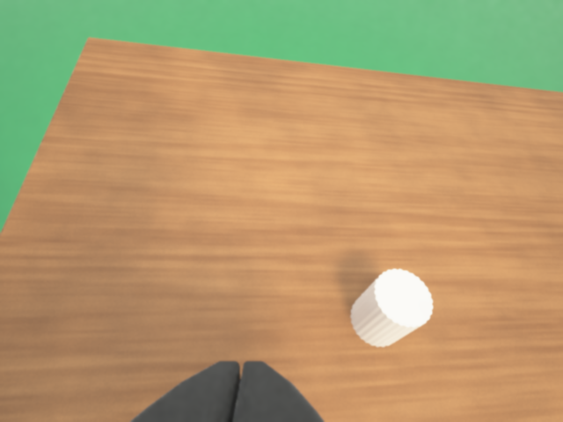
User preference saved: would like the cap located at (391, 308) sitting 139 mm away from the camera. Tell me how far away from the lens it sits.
Estimated at 142 mm.
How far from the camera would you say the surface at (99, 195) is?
It's 185 mm away.
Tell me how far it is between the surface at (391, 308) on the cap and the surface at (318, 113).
Roughly 159 mm in a straight line.
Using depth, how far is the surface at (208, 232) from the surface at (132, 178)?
Around 55 mm.
